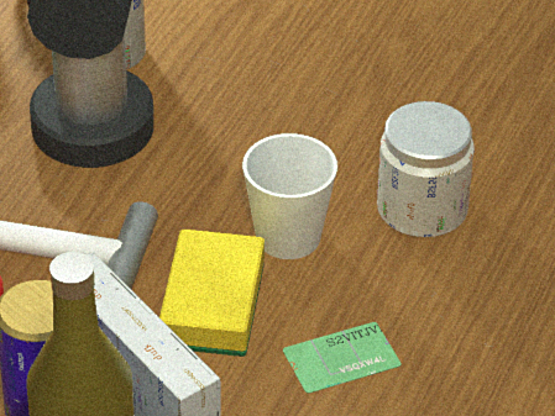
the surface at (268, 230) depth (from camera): 2 m
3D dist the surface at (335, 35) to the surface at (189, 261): 0.4 m
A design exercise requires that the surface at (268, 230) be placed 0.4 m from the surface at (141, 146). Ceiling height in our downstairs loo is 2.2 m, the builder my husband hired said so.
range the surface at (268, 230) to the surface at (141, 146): 0.2 m
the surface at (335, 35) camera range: 2.3 m
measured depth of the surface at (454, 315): 2 m
